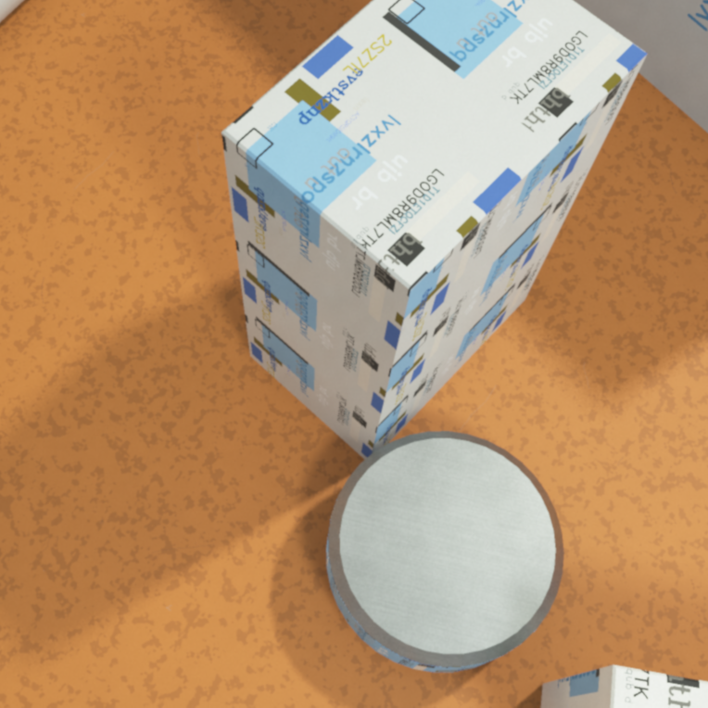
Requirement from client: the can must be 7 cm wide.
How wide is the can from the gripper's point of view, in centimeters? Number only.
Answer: 8.6
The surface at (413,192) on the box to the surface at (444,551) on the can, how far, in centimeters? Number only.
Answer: 15.2
